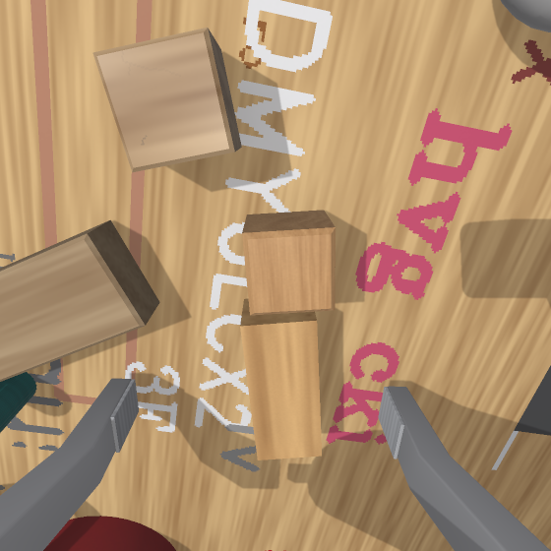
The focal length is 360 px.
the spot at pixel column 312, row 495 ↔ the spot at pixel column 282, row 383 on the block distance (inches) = 3
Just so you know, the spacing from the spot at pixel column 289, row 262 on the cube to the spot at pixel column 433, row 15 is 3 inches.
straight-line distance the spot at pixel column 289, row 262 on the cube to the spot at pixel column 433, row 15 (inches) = 3
